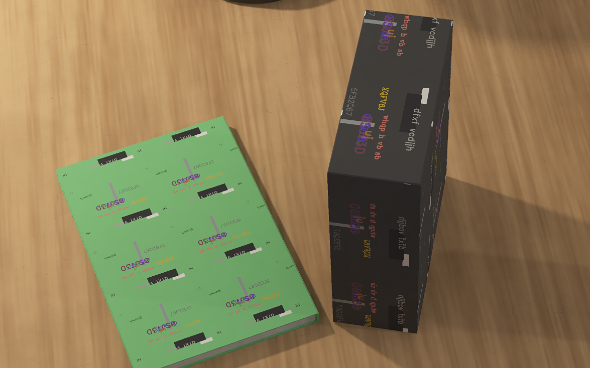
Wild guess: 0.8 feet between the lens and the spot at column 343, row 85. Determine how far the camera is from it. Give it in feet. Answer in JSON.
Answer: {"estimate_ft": 5.1}
